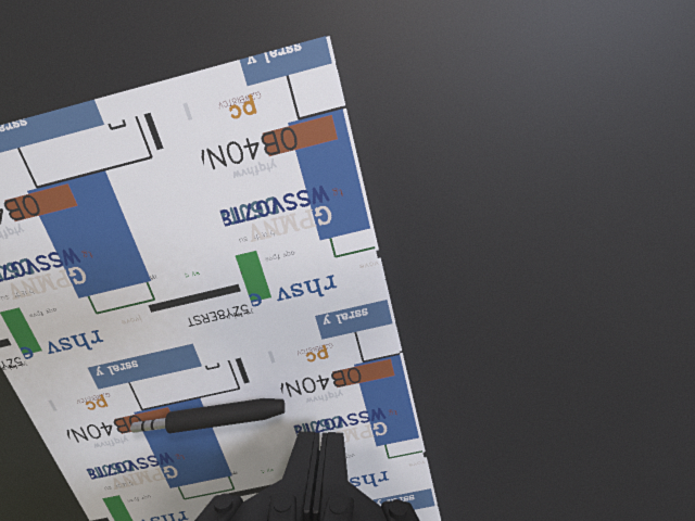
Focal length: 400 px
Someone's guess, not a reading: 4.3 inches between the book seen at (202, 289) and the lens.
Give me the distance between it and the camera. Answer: Roughly 5.2 inches from the viewpoint.
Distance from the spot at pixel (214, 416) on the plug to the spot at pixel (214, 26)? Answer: The distance is about 5 inches.
